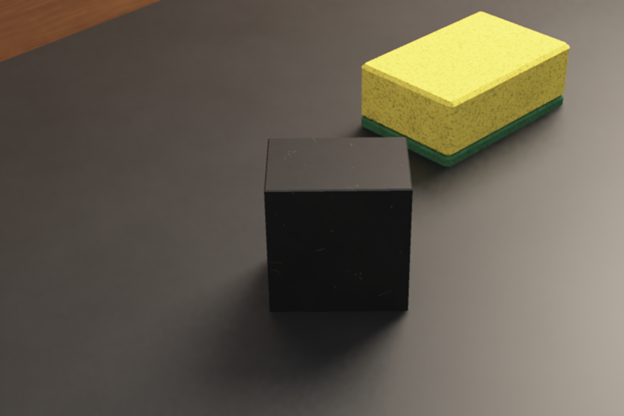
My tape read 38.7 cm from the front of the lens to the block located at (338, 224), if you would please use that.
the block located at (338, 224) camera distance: 38.7 cm
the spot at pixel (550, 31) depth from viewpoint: 60.2 cm
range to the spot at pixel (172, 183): 48.2 cm
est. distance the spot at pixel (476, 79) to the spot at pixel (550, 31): 13.2 cm
